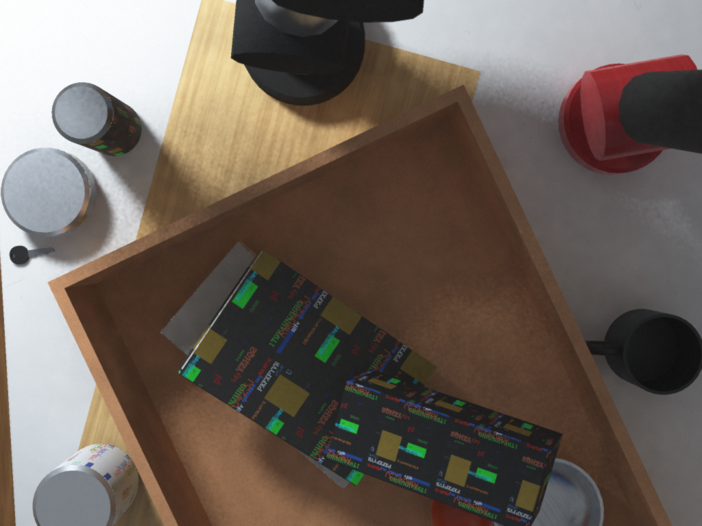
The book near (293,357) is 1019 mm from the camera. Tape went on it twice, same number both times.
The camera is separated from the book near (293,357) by 1019 mm.
